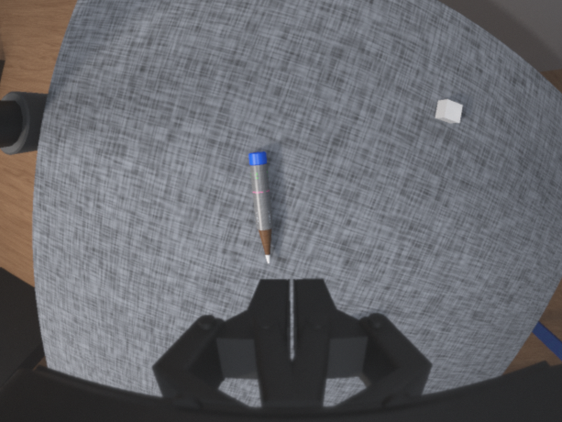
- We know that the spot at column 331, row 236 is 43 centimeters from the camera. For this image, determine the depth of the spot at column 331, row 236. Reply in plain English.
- The depth is 43 centimeters.
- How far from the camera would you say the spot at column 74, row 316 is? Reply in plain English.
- The camera is 47.2 centimeters from the spot at column 74, row 316.
